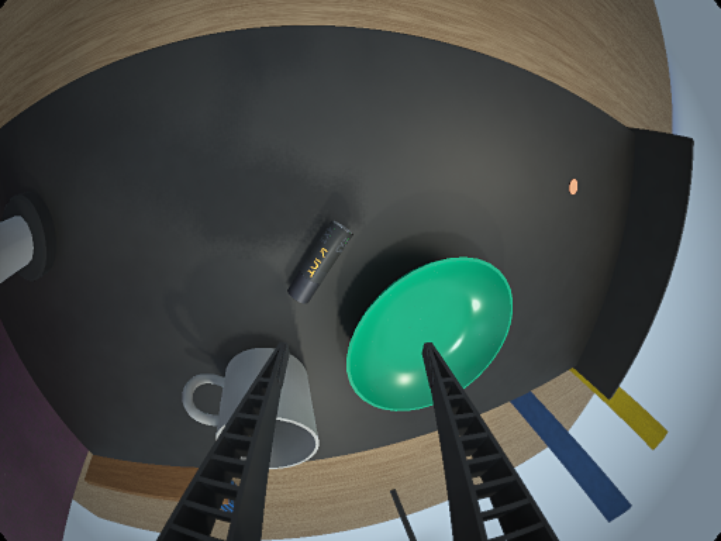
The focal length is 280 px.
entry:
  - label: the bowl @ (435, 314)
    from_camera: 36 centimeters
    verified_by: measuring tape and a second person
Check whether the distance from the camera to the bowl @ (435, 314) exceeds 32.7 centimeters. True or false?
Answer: True
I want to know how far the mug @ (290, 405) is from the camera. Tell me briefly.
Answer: The camera is 25.2 centimeters from the mug @ (290, 405).
